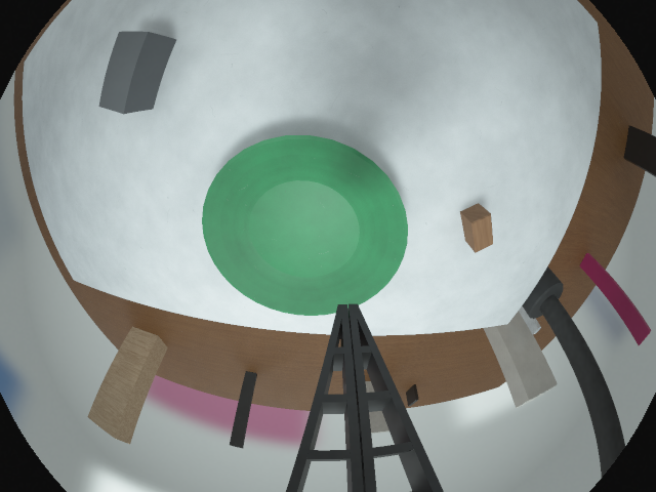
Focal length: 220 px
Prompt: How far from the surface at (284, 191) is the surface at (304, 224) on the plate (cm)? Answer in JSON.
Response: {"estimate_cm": 3.7}

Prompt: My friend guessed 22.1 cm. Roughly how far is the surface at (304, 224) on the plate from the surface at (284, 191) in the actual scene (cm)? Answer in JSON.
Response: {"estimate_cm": 3.7}

